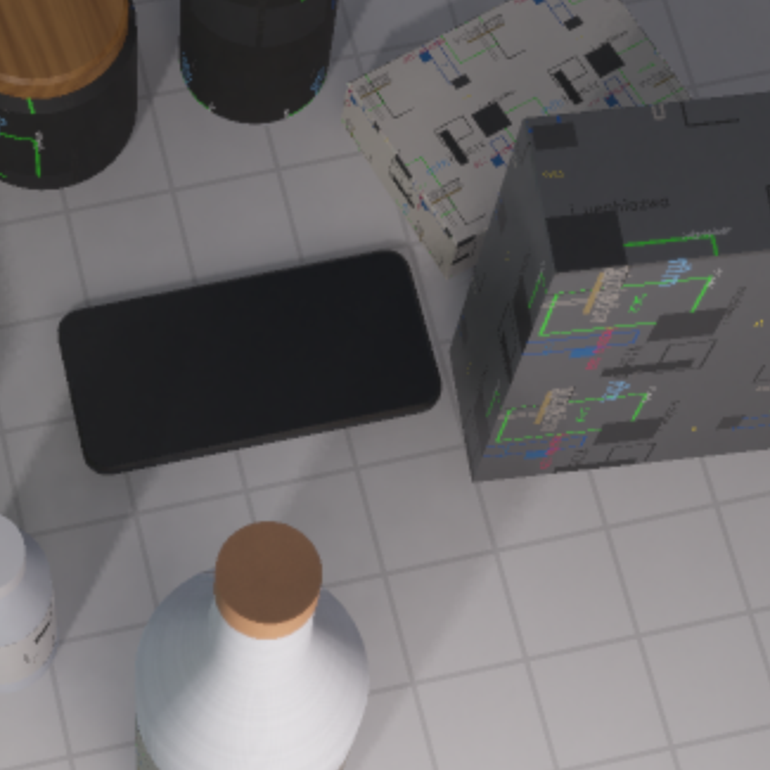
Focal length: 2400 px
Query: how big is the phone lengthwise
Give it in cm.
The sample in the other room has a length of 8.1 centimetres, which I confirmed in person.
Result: 15.2
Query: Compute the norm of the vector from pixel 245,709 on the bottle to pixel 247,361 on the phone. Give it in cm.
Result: 29.5
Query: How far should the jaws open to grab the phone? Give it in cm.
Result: 7.2
